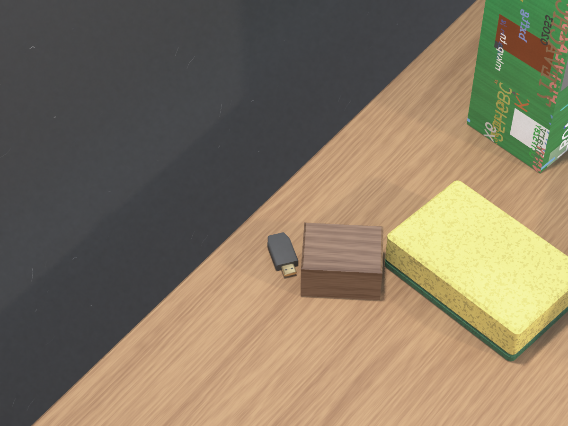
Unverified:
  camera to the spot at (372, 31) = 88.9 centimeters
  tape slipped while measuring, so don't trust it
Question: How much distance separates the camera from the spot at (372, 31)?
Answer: Approx. 111.1 centimeters

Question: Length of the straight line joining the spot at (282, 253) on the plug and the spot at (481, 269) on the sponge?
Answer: Approx. 12.5 centimeters

